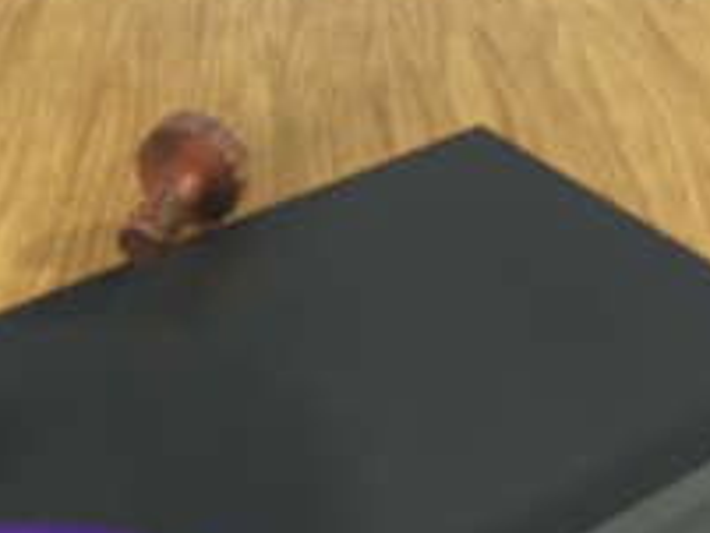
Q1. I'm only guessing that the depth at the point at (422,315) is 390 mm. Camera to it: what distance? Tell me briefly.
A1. Along the camera's viewing axis, the point at (422,315) is 318 mm out.

